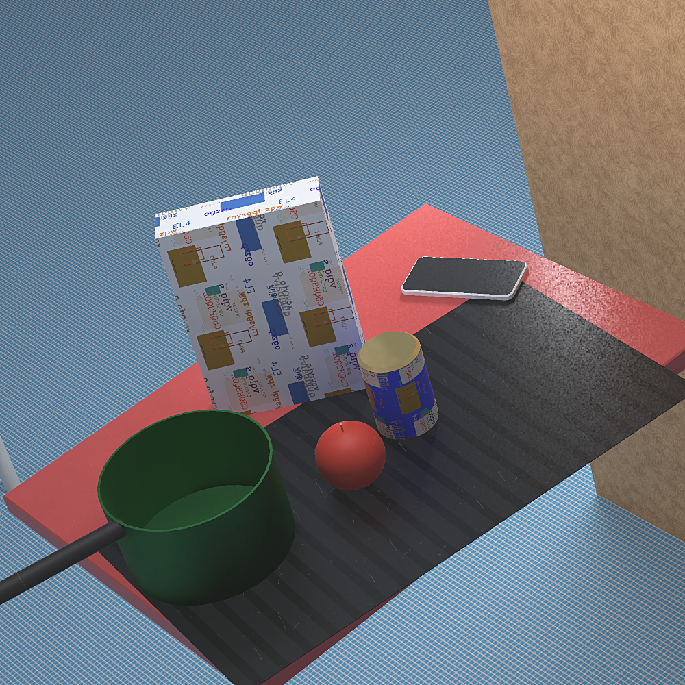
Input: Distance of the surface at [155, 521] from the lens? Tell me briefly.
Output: Estimated at 251 cm.
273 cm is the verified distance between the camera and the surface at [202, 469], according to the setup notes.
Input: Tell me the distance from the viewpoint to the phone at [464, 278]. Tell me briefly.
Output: 297 cm.
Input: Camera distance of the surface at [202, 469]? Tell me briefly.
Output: 273 cm.
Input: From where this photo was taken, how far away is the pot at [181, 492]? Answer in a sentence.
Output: It's 274 cm away.
